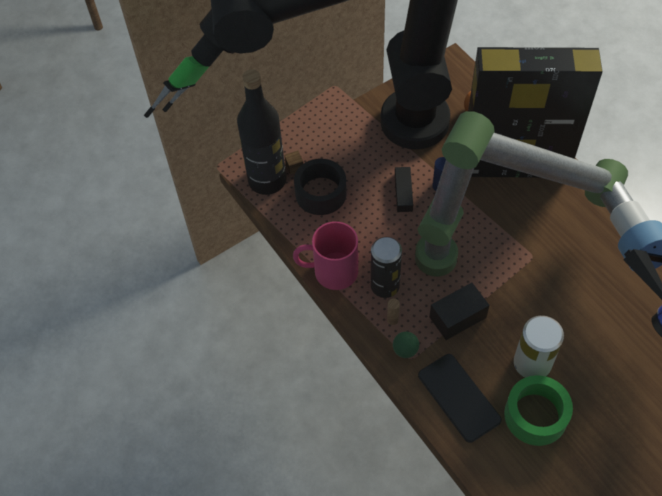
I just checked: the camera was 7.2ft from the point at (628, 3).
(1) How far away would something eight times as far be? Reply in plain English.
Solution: It works out to 57.6ft.
